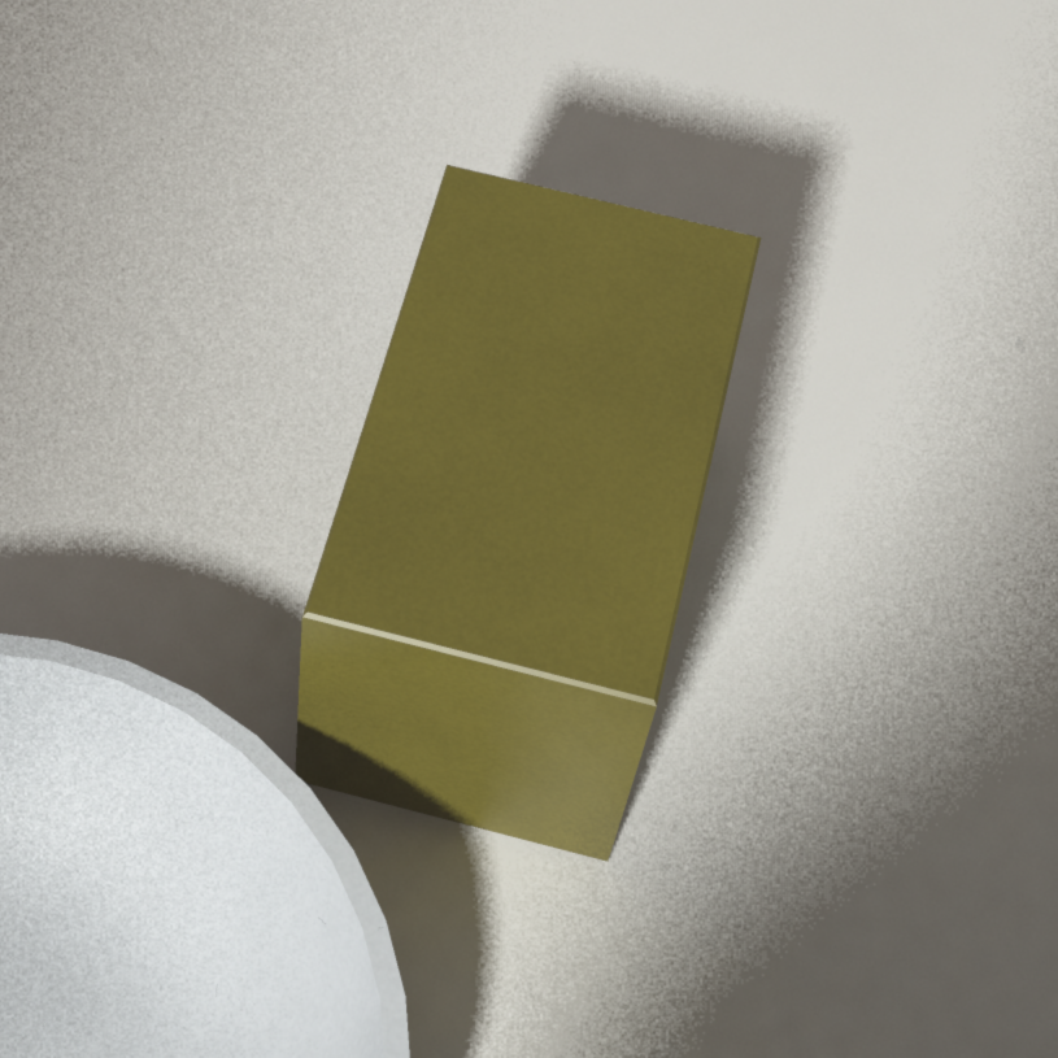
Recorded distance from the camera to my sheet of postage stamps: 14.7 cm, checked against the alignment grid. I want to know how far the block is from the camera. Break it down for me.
True size ≈ 4.3 cm
Endpoints: (350, 470), (691, 551)
Apparent size = √((691 − 350)² + (551 − 470)²) = 350 px
Focal length ≈ 2450 px
Distance from the camera = focal length × true size ÷ apparent size = 2450 × 4.3 ÷ 350 = 30.1 cm
